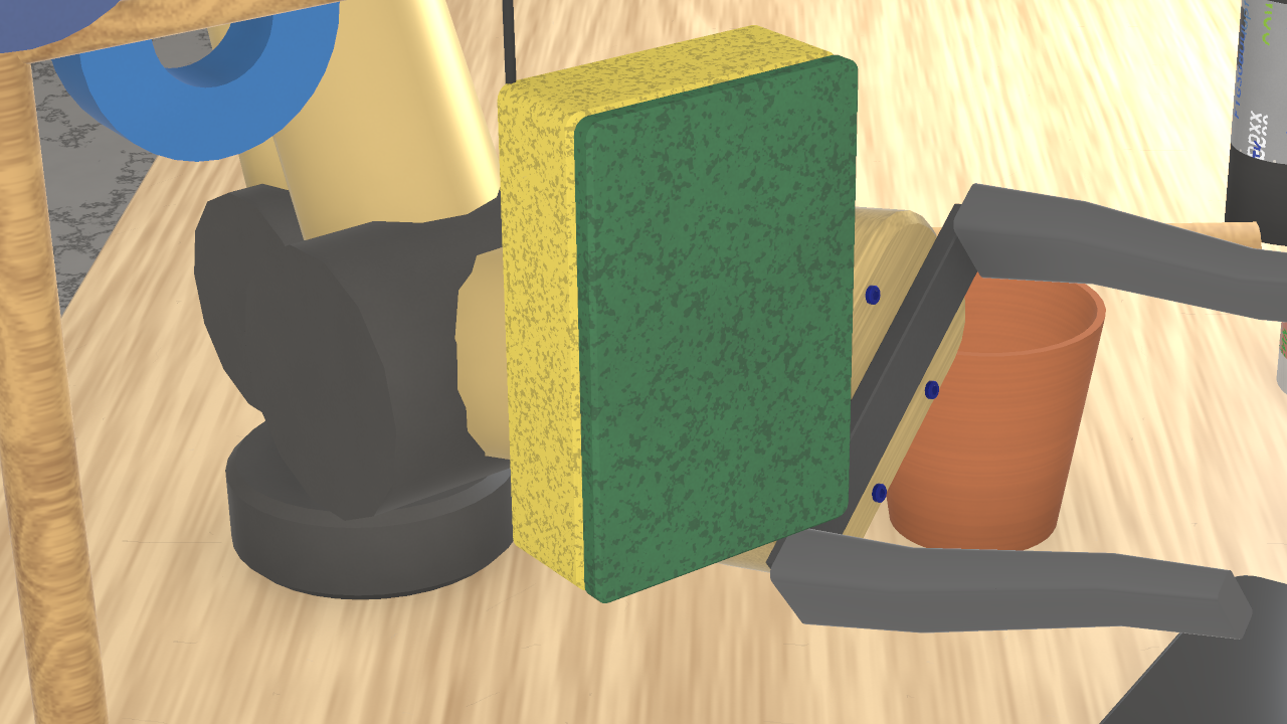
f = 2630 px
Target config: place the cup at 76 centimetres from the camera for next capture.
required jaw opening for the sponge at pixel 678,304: 7.5 centimetres.
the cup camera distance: 92.2 centimetres.
